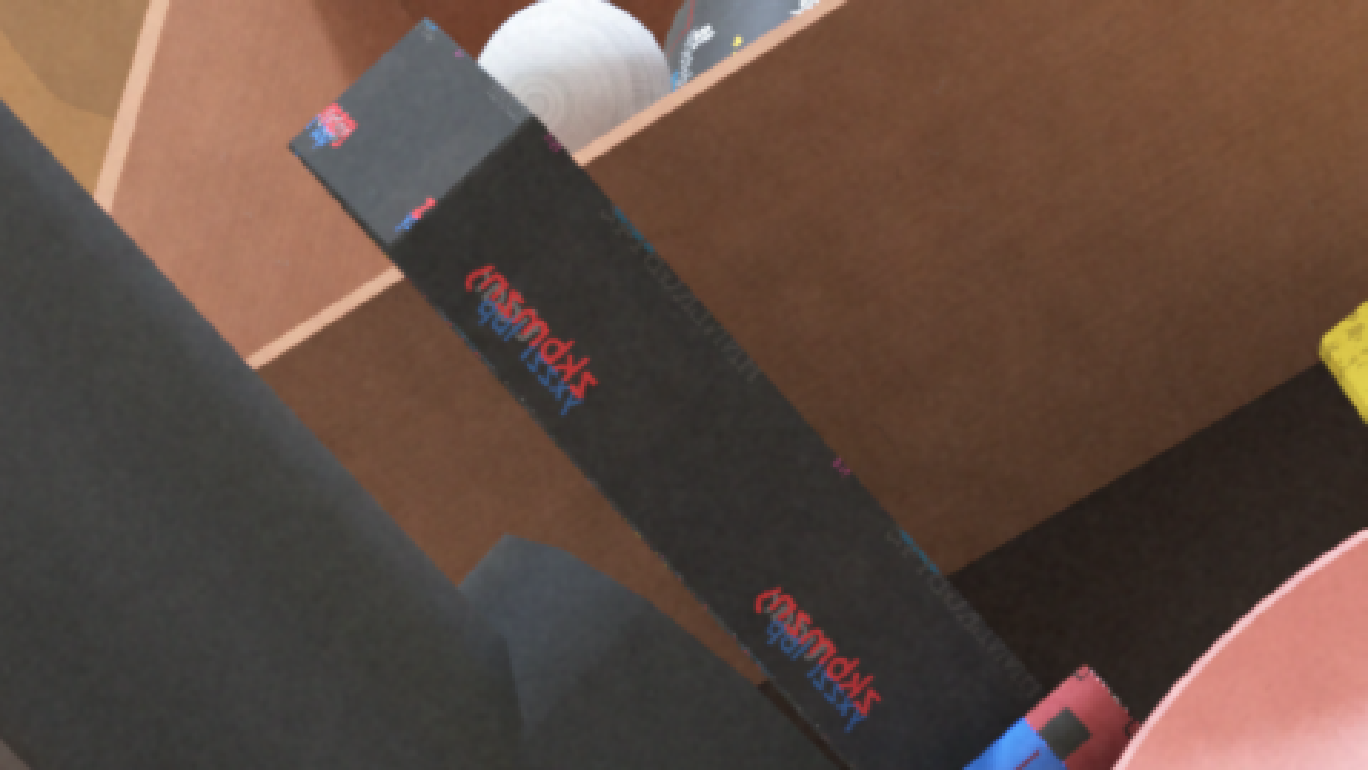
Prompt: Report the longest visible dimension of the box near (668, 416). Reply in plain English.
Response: Estimated 0.18 m.

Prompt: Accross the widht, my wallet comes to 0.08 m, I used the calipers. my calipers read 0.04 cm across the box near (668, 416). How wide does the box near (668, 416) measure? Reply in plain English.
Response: Roughly 0.04 m. The 0.04 cm figure must have the wrong number or unit.

